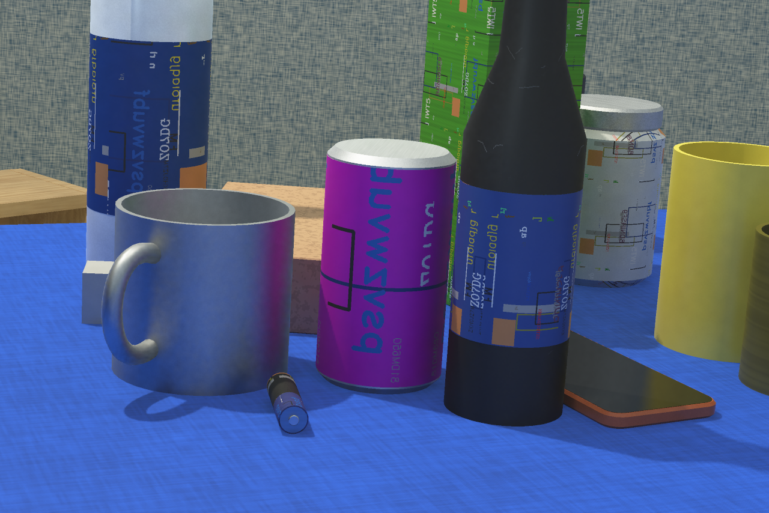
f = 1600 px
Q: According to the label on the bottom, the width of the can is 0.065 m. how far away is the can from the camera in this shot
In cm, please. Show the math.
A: True size = 6.5 cm (as stated)
Edges: (321, 262), (448, 271)
Size in the image = √((448 - 321)² + (271 - 262)²) = 127 px
Depth = focal length × true size / size in the image = 1600 × 6.5 / 127 = 81.9 cm
